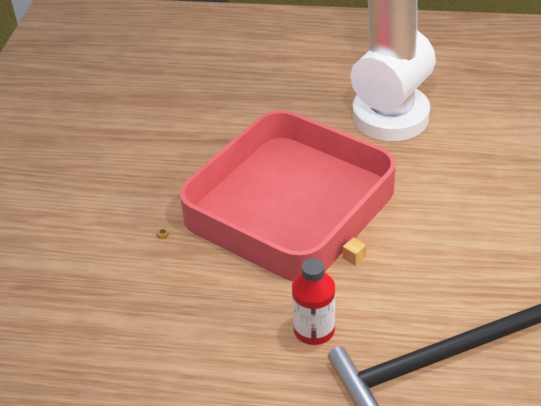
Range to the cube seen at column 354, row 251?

That's 1.39 m.

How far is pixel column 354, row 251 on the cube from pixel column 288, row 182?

They're about 0.21 m apart.

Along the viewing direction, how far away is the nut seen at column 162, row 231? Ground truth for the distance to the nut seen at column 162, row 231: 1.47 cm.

I think there's been a mix-up: it looks like 1.47 m, not 1.47 cm.

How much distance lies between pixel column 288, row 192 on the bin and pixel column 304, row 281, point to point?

0.31 m or so.

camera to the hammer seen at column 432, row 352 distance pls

About 1.24 m.

